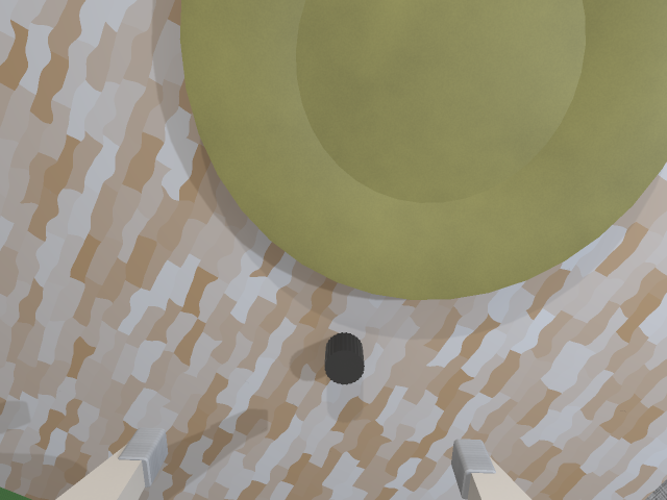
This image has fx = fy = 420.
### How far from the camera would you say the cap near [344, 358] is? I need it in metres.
0.22 meters

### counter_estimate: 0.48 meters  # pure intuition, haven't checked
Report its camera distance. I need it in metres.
0.22 meters

